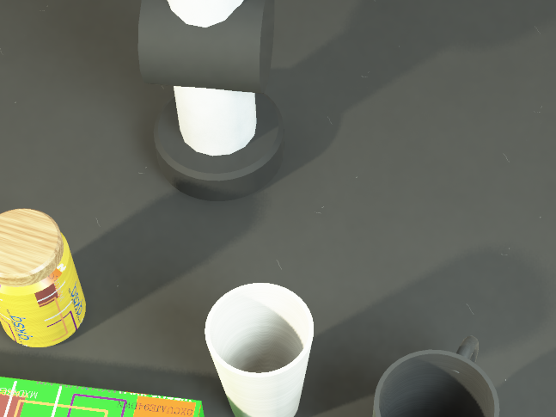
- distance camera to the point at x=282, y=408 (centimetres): 81
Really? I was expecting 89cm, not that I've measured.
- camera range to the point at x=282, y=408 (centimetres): 81
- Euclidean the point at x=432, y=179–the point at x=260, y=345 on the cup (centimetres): 22
